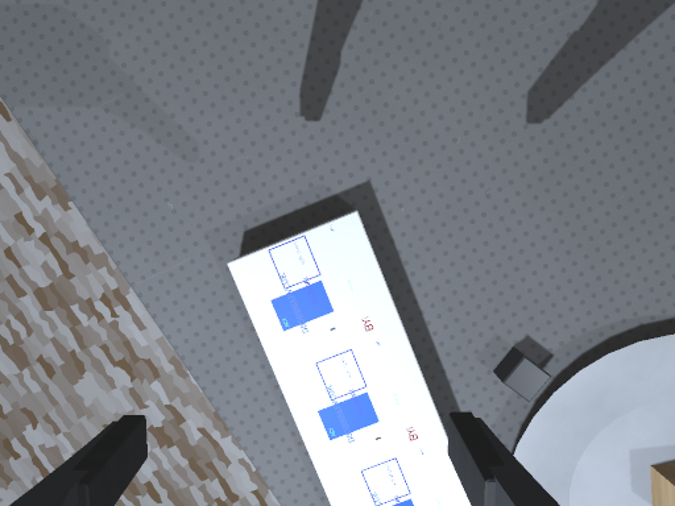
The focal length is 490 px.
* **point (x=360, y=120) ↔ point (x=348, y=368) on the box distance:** 171 mm
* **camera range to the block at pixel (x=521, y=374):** 338 mm
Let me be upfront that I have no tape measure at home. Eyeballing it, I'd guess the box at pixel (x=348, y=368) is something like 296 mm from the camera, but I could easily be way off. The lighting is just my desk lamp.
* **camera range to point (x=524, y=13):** 336 mm
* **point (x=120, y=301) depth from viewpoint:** 1181 mm
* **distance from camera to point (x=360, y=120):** 345 mm
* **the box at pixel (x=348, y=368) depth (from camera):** 324 mm
